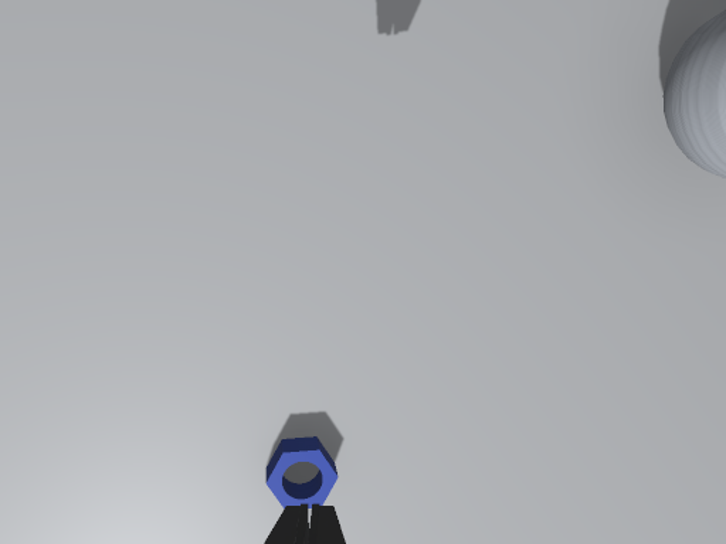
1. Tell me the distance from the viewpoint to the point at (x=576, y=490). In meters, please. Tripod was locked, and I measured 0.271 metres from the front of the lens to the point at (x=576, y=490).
0.271 metres
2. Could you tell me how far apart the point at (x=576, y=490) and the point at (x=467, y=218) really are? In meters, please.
0.114 metres
